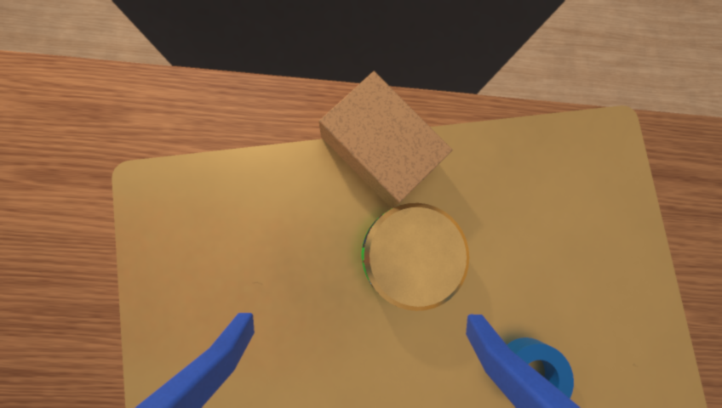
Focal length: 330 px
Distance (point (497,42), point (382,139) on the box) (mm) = 709
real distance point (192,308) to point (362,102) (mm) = 220
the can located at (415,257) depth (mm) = 257
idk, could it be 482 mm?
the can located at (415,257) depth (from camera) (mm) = 257
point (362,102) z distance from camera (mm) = 262
